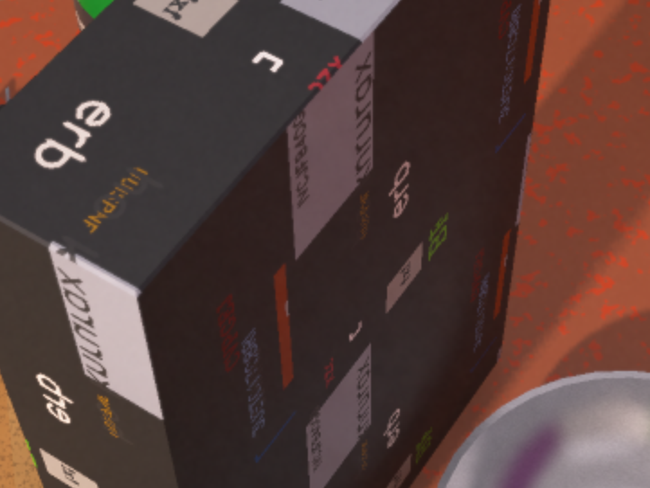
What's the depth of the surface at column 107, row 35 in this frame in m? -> approx. 0.344 m
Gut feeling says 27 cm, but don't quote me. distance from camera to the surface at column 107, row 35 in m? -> approx. 0.344 m
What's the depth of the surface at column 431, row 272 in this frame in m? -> approx. 0.472 m
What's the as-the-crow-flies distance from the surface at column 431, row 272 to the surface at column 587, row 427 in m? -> approx. 0.132 m
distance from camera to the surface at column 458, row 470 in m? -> approx. 0.541 m
